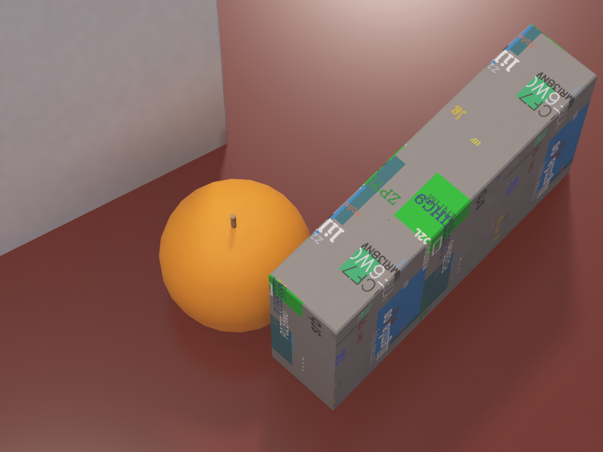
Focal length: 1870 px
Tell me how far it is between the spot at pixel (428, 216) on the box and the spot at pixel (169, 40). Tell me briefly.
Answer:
Around 13.6 centimetres, point to point.
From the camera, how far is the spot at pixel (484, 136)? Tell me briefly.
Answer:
81.5 centimetres or so.
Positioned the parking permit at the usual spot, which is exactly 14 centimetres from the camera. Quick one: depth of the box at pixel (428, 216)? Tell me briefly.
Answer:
Its depth is about 79.9 centimetres.
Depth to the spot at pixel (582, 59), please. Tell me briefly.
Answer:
I'd say 94.4 centimetres.
